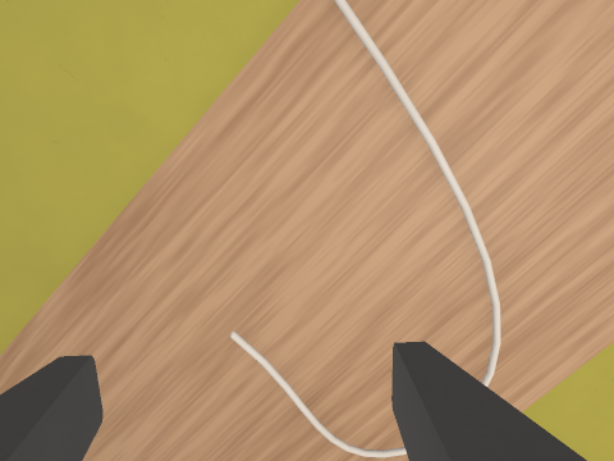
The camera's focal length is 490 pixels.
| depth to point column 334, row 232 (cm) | 29 |
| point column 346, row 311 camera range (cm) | 30.8 |
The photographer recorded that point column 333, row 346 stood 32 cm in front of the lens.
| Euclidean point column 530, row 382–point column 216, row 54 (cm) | 29.1 |
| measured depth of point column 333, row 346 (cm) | 32 |
